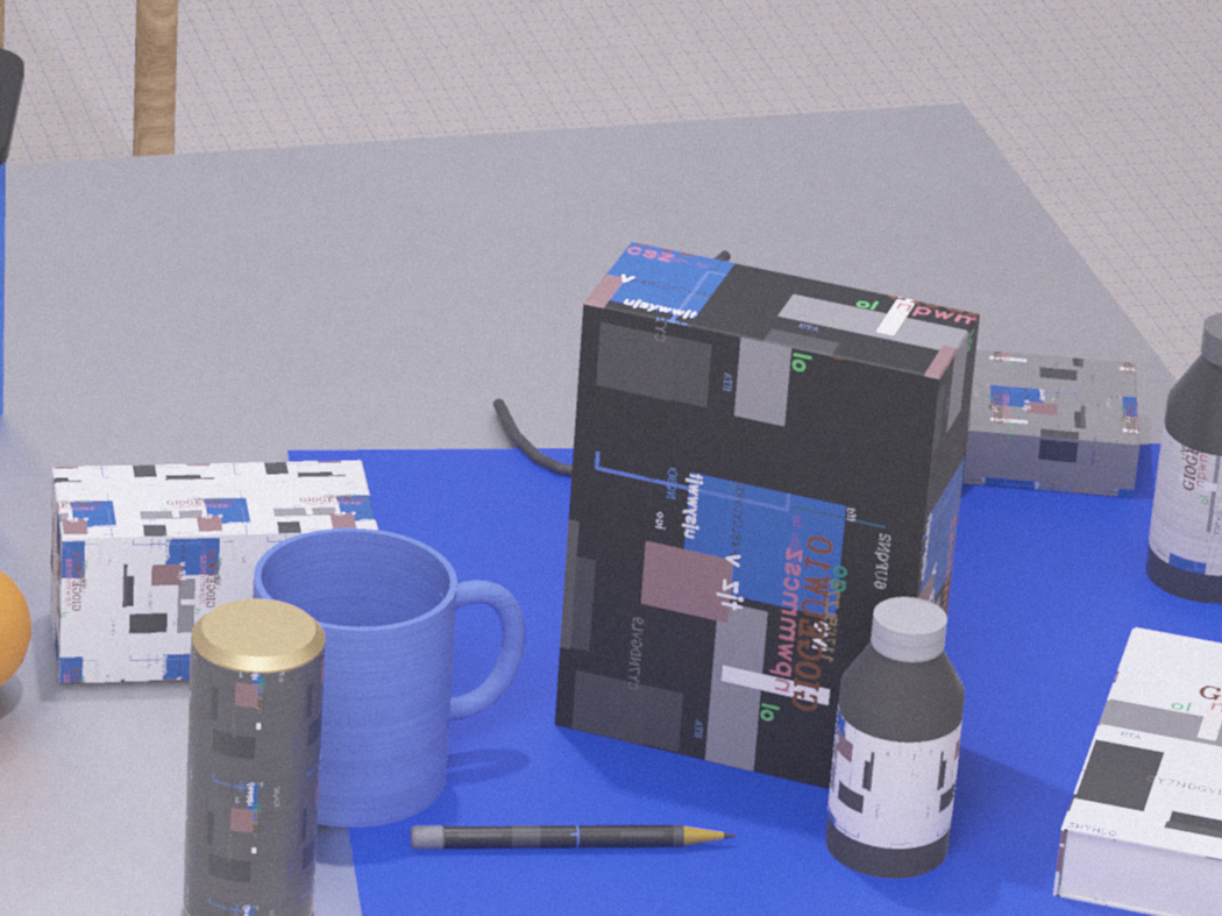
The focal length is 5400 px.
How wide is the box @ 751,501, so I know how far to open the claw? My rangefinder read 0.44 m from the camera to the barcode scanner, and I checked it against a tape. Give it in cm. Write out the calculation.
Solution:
Depth ~ 227.3 cm
Edge pixels: (570, 498), (954, 539)
Apparent span = sqrt((954 - 570)**2 + (539 - 498)**2) = 386 px
Physical span = depth * apparent span / focal length = 227.3 * 386 / 5400 = 16.2 cm
